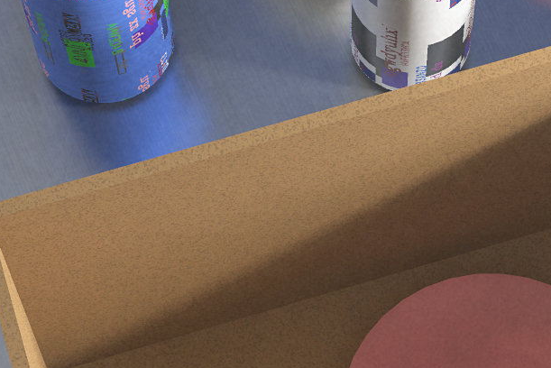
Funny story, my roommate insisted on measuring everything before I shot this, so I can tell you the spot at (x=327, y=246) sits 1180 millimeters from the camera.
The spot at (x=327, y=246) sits 1180 millimeters from the camera.
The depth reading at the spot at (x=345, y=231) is 1168 millimeters.
